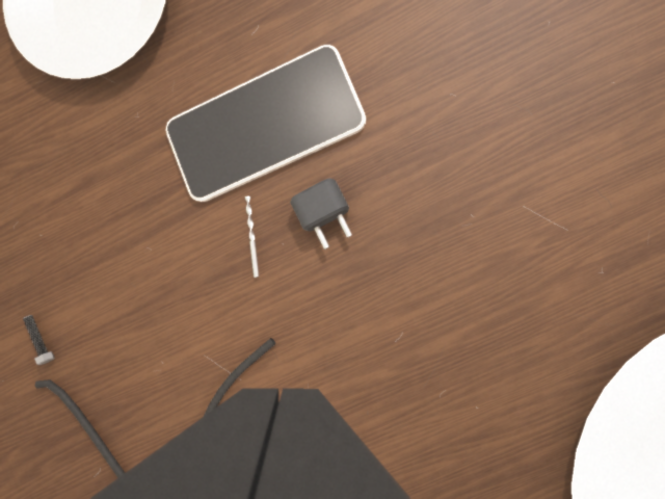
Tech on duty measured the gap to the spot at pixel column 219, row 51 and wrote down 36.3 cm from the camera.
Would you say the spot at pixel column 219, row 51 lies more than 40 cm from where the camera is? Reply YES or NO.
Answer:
NO
